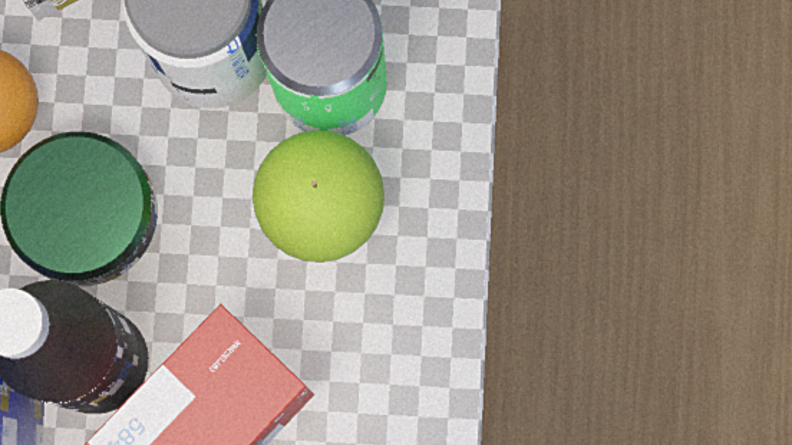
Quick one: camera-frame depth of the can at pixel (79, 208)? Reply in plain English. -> Estimated at 1066 mm.
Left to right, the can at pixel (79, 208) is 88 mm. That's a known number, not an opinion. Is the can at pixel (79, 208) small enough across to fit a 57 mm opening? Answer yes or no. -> No
